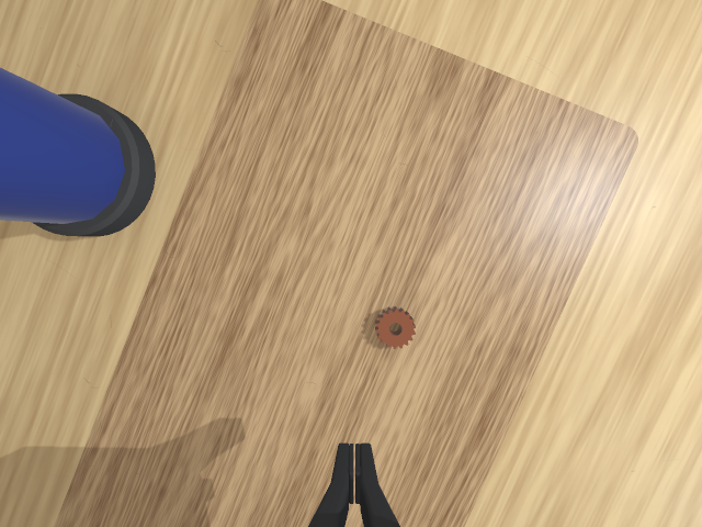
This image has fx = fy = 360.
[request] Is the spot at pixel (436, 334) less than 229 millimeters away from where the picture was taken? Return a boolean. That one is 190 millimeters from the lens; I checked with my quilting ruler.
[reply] true
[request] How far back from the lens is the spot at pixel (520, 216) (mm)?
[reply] The spot at pixel (520, 216) has a depth from the camera of 186 millimeters.
